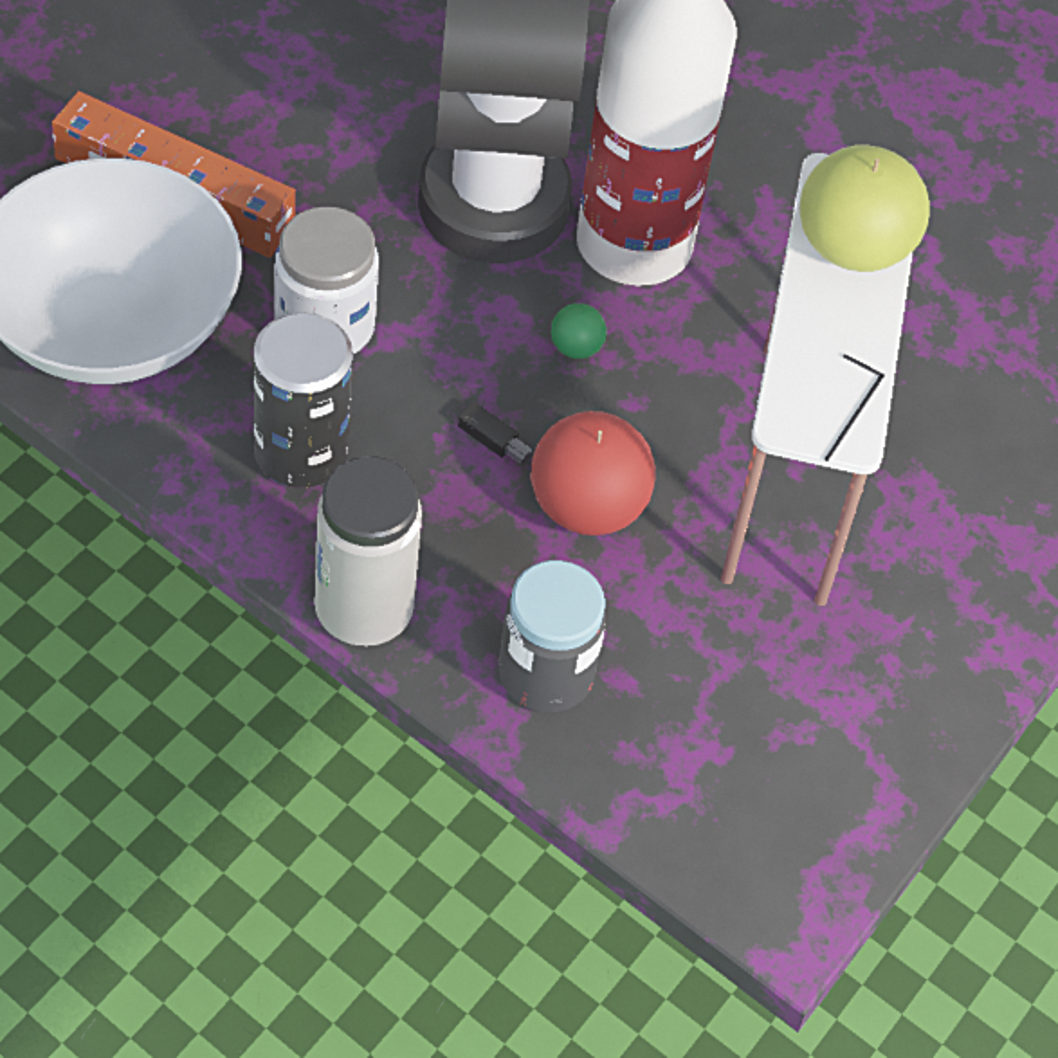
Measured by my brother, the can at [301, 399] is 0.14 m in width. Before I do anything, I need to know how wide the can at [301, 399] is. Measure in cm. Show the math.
Actual size: about 14.0 cm (as stated)
Answer: 14.0 cm
